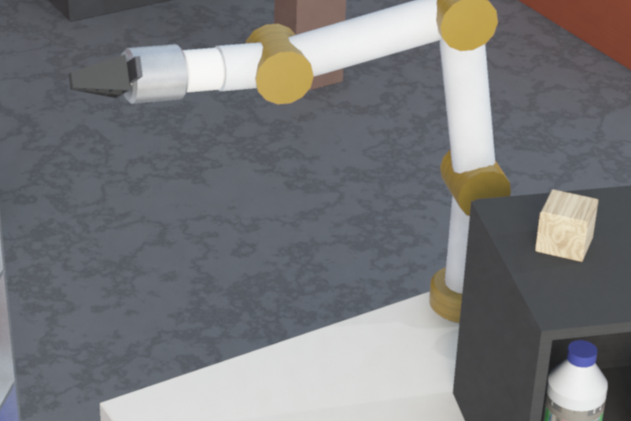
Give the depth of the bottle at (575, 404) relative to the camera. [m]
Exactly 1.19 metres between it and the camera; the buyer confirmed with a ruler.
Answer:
1.19 metres
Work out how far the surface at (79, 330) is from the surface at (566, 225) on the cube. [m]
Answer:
1.2 metres
